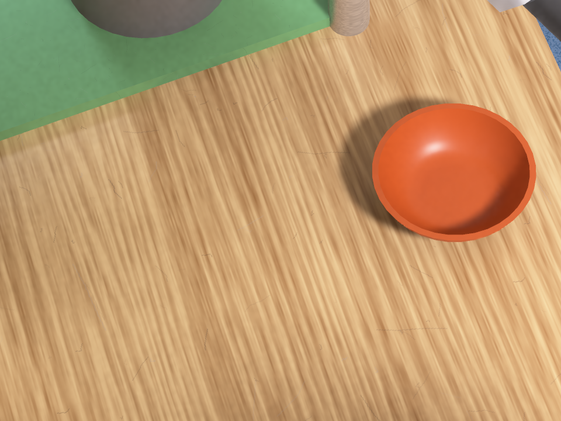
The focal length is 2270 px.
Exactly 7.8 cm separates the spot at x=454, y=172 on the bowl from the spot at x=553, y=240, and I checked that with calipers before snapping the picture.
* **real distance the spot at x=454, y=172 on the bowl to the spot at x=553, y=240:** 7.8 cm
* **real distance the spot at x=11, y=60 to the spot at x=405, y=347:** 33.4 cm
